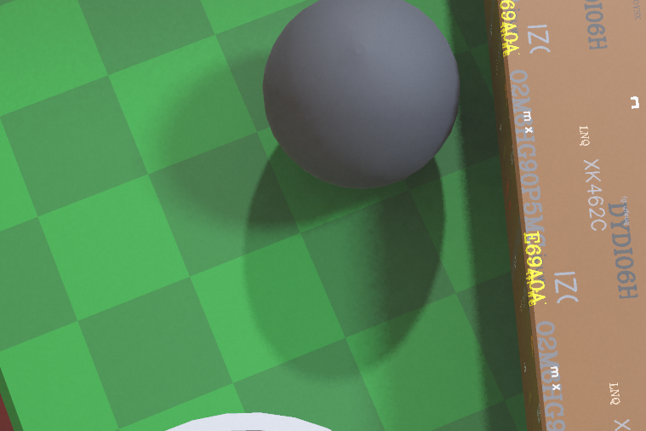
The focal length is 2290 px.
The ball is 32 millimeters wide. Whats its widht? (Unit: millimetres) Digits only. 32
